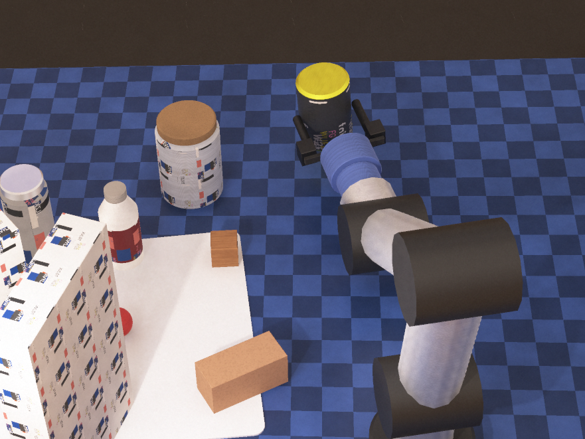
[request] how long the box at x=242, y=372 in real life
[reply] 0.4 ft
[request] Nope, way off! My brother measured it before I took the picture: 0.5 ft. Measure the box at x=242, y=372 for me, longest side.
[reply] 0.5 ft
